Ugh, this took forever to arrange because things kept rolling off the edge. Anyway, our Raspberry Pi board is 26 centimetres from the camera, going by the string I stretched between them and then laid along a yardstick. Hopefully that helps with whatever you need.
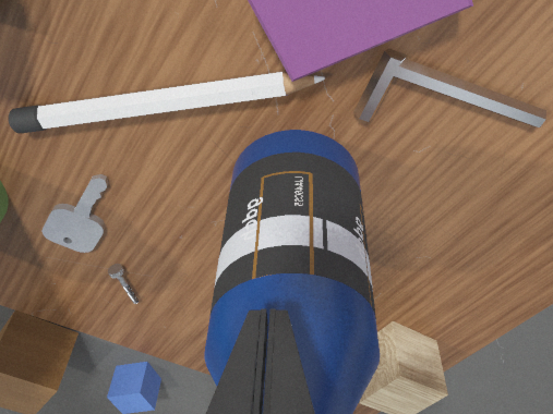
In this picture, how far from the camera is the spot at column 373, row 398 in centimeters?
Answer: 28.9 centimetres
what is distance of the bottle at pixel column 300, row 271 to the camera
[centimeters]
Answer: 16.1 centimetres
